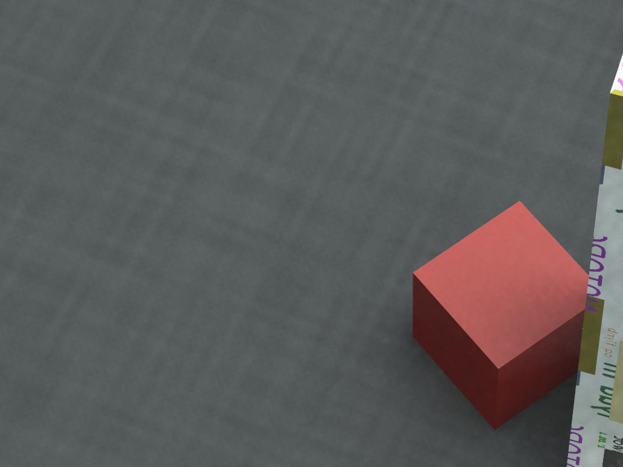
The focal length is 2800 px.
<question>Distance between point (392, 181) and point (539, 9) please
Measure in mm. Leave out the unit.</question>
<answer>79</answer>
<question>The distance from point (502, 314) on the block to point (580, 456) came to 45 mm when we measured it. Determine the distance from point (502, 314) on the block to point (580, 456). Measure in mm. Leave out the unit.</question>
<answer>45</answer>
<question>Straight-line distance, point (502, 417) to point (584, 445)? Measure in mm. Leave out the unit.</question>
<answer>38</answer>
